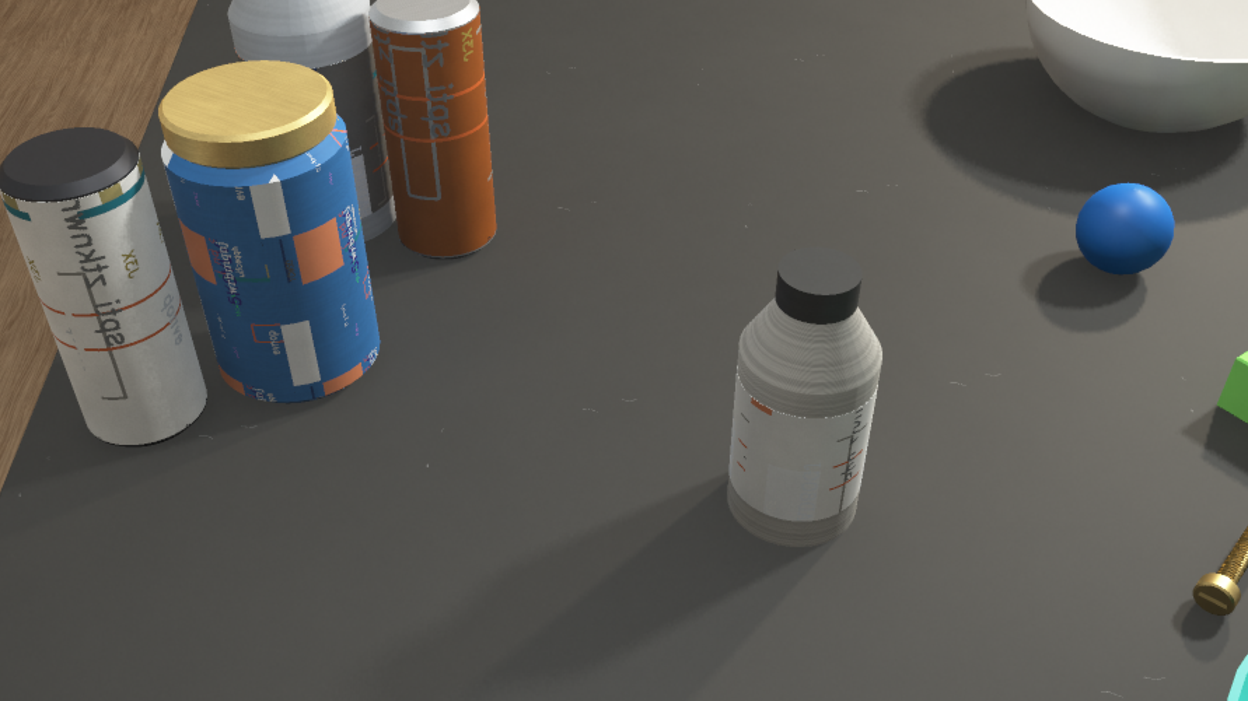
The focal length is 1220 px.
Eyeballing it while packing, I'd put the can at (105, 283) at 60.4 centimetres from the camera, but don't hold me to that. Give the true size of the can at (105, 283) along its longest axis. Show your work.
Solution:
Distance from the camera ≈ 50.8 cm
Edges: (55, 130), (159, 442)
Apparent size = sqrt((159 - 55)^2 + (442 - 130)^2) = 329 px
True size = distance from the camera * apparent size / focal length = 50.8 * 329 / 1220 = 13.7 cm
